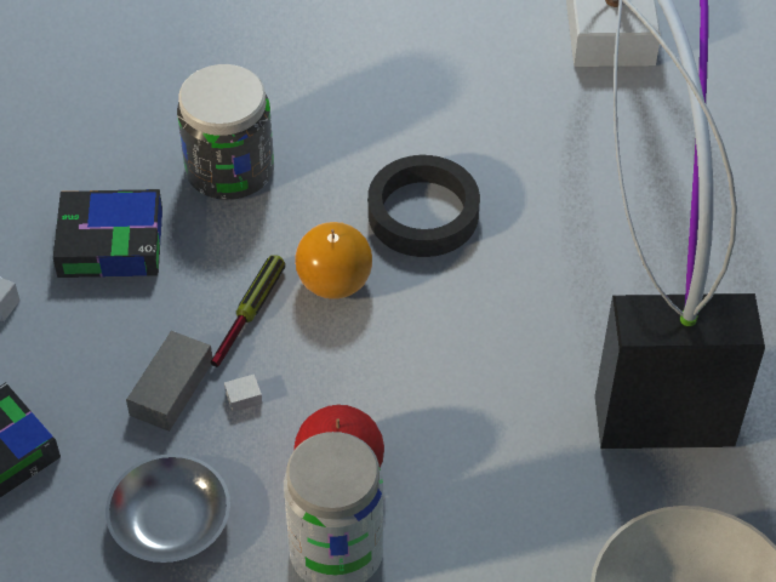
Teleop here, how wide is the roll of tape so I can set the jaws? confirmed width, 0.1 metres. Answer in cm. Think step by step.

Real span = 10.0 cm (from the question)
No estimate is needed, so the answer is 10.0 cm.
